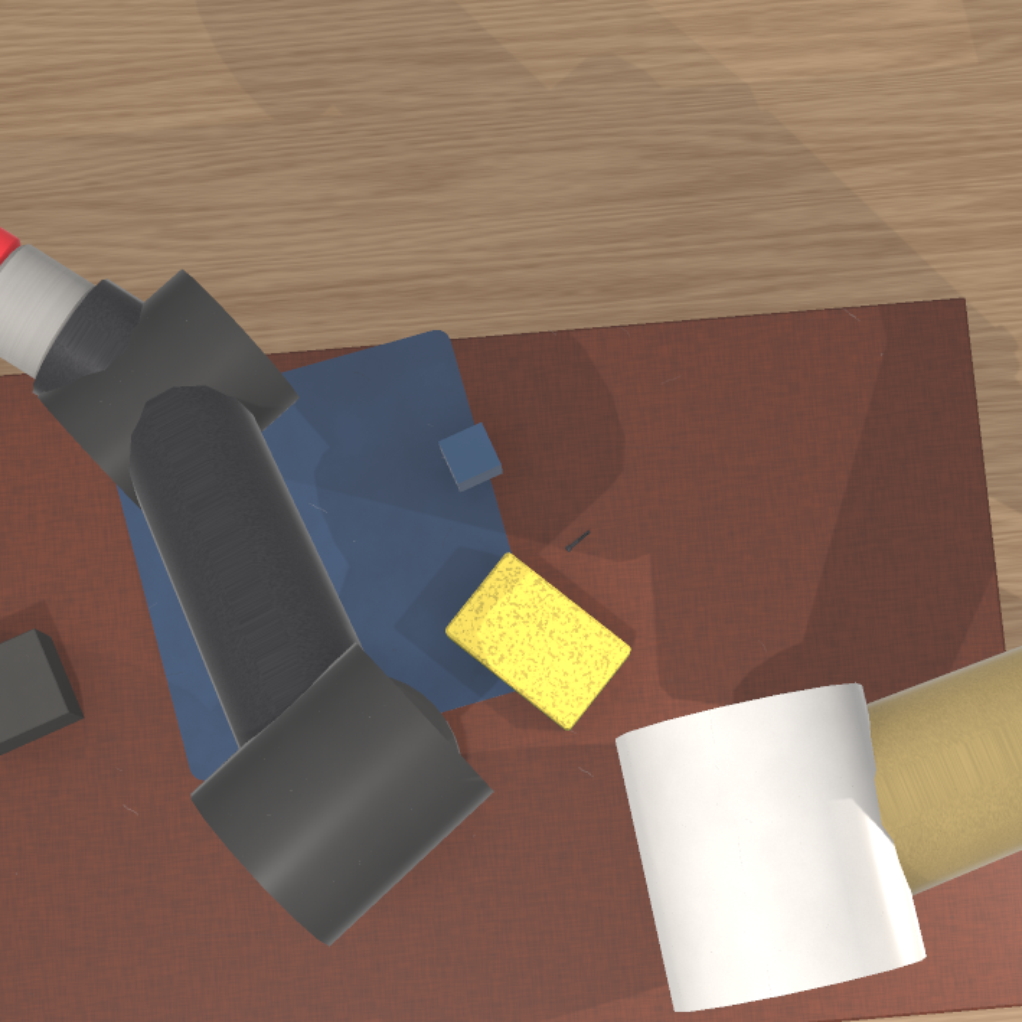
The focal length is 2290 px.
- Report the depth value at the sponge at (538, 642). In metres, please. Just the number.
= 1.59
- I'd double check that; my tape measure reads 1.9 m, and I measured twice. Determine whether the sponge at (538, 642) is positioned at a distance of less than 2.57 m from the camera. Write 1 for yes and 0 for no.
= 1
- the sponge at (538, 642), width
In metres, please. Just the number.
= 0.09
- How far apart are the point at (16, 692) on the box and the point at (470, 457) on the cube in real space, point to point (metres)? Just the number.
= 0.42
